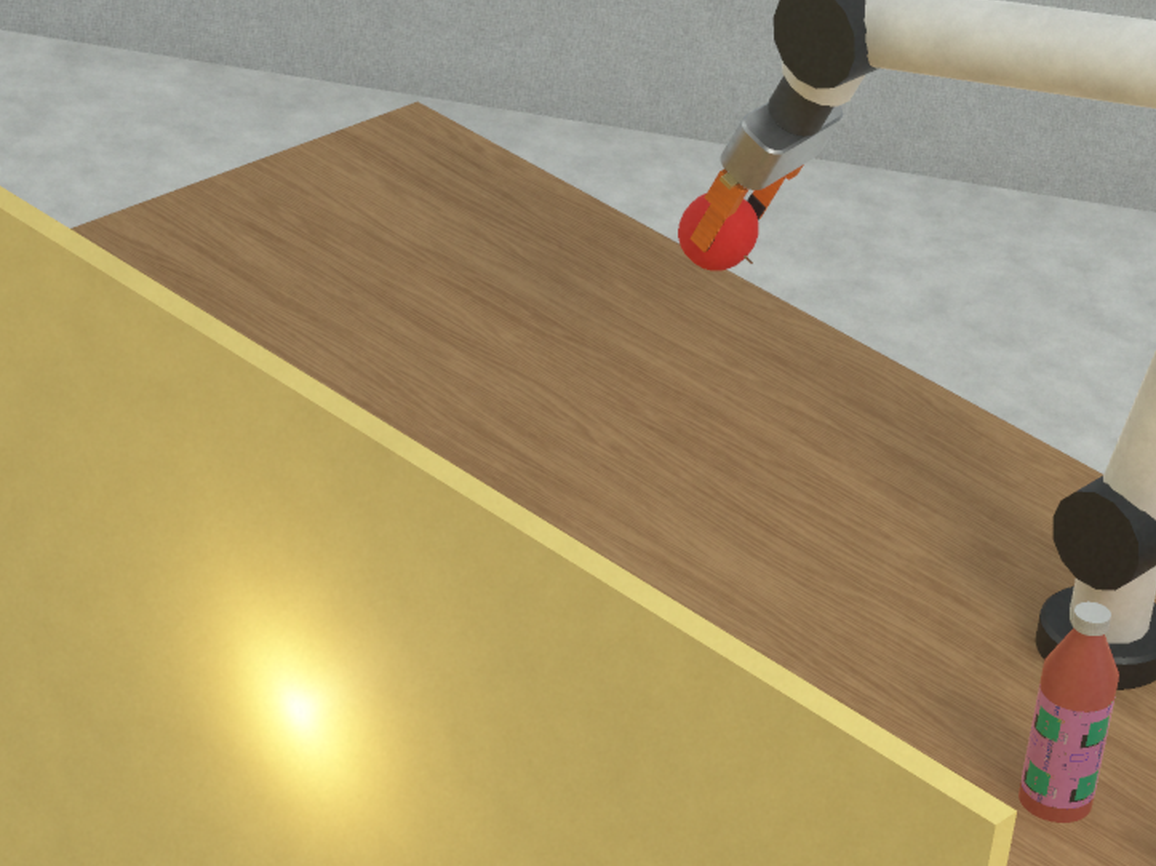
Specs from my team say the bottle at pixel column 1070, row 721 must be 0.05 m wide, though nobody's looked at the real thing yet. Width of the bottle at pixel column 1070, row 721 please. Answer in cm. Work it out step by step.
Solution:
Depth ≈ 294.2 cm
Endpoints: (1037, 705), (1109, 719)
Size in pixels = √((1109 − 1037)² + (719 − 705)²) = 73 px
Focal length ≈ 3590 px
Physical size = depth × size in pixels ÷ focal length = 294.2 × 73 ÷ 3590 = 6.0 cm
